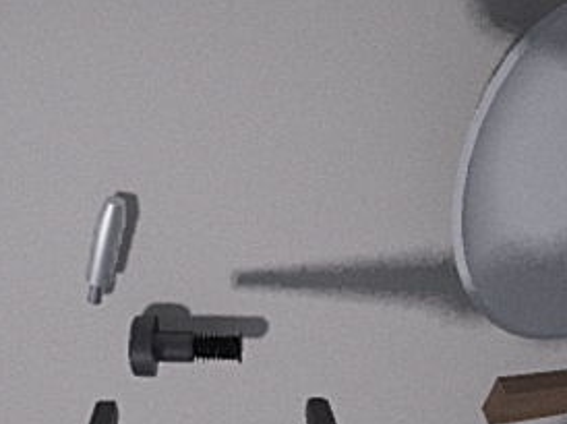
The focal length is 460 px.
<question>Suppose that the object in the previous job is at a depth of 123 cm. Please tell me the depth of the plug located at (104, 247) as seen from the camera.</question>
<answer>approximately 13.6 cm</answer>
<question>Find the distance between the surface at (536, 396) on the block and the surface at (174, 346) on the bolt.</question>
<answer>approximately 17.8 cm</answer>
